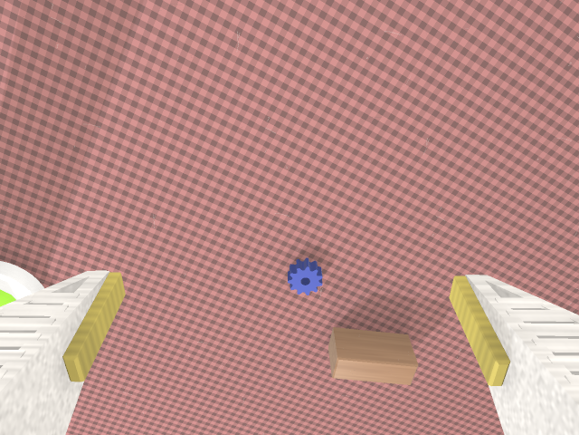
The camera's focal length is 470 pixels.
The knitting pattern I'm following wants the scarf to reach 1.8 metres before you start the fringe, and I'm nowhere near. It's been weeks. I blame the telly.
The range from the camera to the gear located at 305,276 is 0.438 metres.
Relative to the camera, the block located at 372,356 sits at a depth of 0.457 metres.
